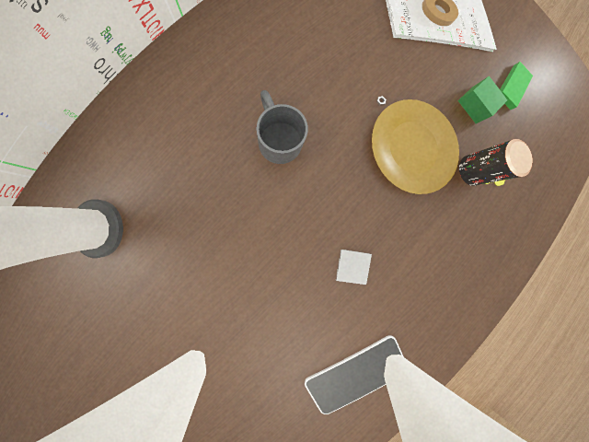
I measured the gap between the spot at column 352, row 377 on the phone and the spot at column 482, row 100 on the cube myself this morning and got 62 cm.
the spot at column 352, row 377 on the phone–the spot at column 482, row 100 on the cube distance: 62 cm
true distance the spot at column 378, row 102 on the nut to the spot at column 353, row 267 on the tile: 33 cm
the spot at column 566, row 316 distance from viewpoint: 177 cm
